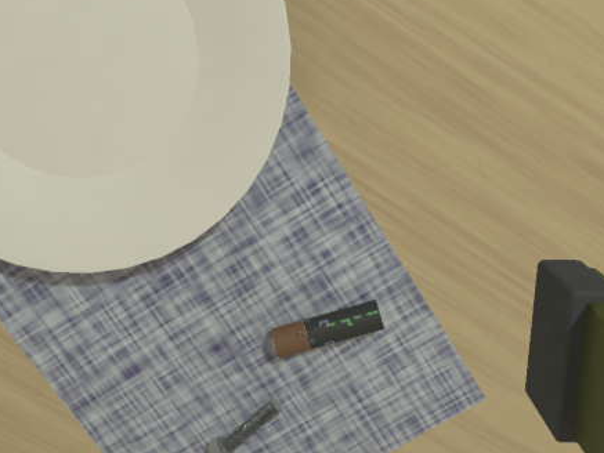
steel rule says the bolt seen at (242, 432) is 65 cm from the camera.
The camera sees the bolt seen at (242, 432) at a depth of 65 cm.
